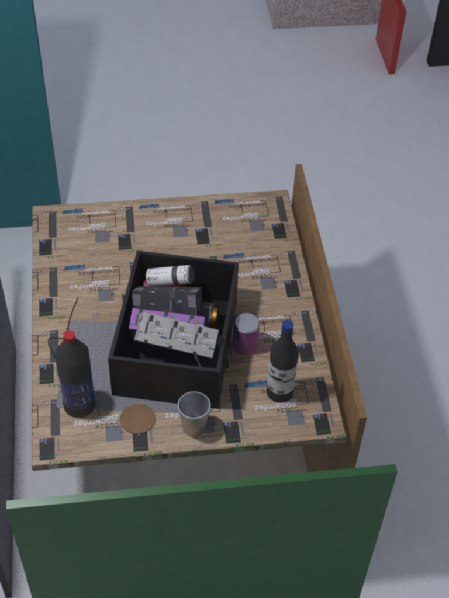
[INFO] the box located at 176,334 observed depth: 2.63 meters
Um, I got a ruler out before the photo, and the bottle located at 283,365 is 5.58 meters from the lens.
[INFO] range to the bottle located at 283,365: 5.58 meters
